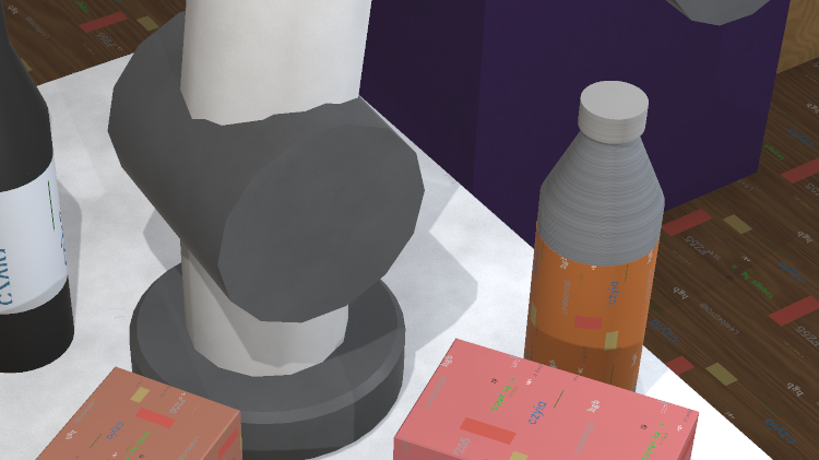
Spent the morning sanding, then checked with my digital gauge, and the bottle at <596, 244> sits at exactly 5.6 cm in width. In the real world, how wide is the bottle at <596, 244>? 5.6 cm
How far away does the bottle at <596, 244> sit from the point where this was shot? 87.3 cm
